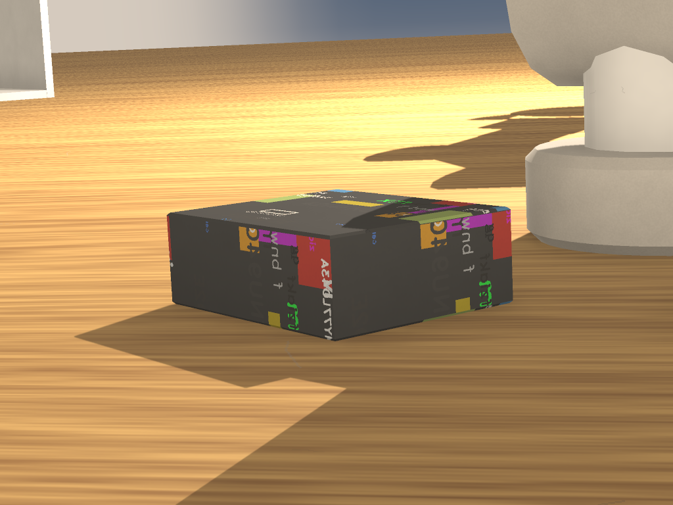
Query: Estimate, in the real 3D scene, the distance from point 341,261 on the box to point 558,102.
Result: Roughly 98.3 centimetres.
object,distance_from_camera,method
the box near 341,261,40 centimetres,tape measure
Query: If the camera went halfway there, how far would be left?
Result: 20 centimetres.
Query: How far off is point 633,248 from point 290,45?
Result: Roughly 419.2 centimetres.
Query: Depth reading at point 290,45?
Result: Roughly 464.6 centimetres.
